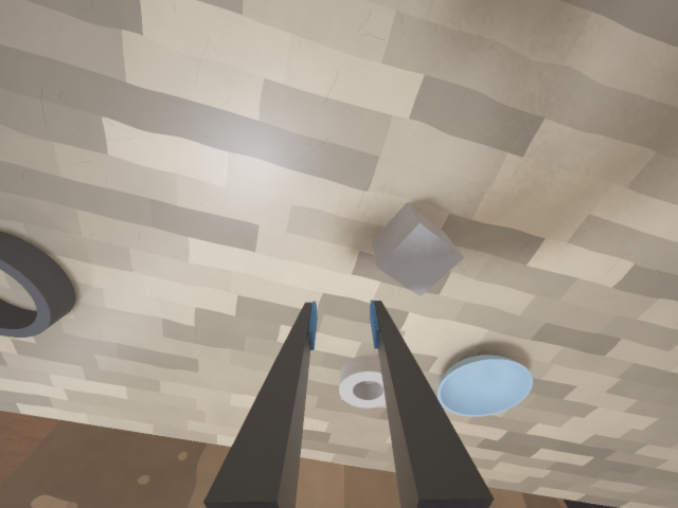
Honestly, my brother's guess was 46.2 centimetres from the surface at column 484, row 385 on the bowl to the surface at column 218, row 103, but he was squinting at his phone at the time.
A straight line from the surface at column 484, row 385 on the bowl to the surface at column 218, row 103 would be 35.5 centimetres long.
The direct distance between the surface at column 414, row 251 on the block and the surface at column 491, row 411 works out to 23.5 centimetres.
